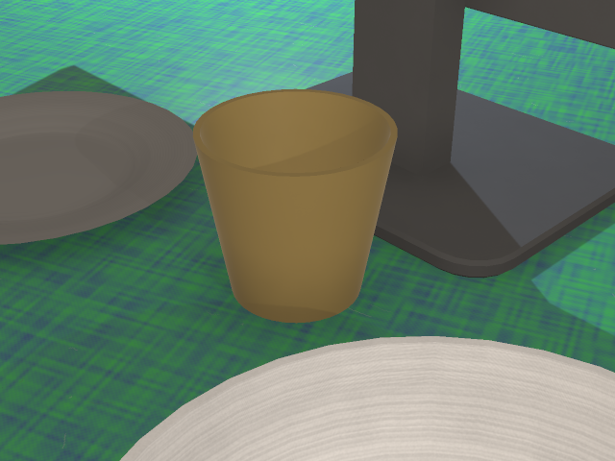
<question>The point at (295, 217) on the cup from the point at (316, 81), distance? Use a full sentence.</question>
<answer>In the real scene, the point at (295, 217) on the cup and the point at (316, 81) are separated by 30 centimetres, point to point.</answer>
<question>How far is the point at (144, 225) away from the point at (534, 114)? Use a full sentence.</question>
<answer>Measured point to point, the point at (144, 225) and the point at (534, 114) are 27.5 centimetres apart.</answer>
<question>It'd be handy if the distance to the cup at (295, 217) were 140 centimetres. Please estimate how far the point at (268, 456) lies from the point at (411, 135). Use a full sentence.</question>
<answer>The straight-line distance between the point at (268, 456) and the point at (411, 135) is 26.1 centimetres.</answer>
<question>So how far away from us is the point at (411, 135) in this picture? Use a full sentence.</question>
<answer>The camera is separated from the point at (411, 135) by 49.2 centimetres.</answer>
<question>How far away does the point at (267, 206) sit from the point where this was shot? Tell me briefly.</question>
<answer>The camera depth at the point at (267, 206) is 35.9 centimetres.</answer>
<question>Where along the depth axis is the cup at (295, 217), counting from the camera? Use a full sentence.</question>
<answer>The range from the camera to the cup at (295, 217) is 36 centimetres.</answer>
